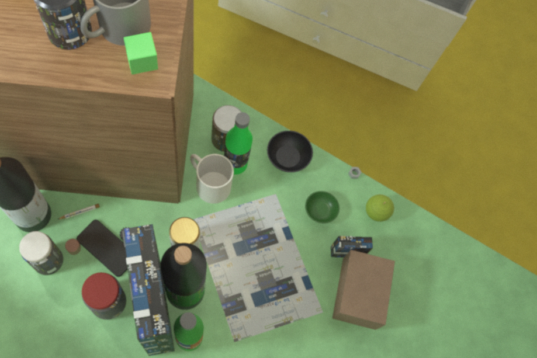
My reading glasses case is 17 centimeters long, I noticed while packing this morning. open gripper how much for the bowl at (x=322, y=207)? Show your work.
Depth ~ 140.0 cm
Endpoints: (305, 207), (339, 207)
Size in pixels = 339 - 305 = 34 px
Focal length ~ 590 px
True size = depth * size in pixels / focal length = 140.0 * 34 / 590 = 8.1 cm
